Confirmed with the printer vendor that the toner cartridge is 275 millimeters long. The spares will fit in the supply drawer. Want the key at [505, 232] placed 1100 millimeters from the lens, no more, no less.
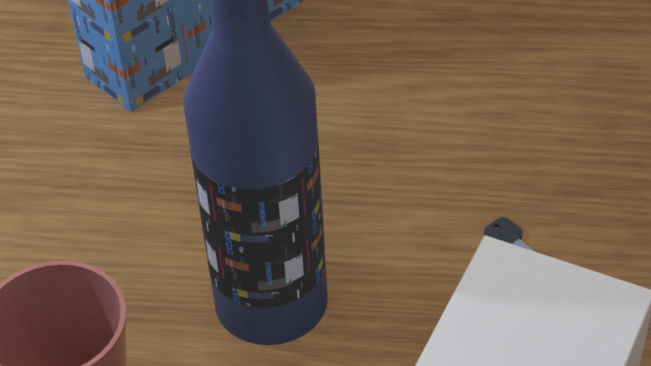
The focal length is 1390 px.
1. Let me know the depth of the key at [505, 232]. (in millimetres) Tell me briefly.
959 millimeters from the camera.
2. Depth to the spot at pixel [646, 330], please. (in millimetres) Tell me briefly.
Its depth is about 818 millimeters.
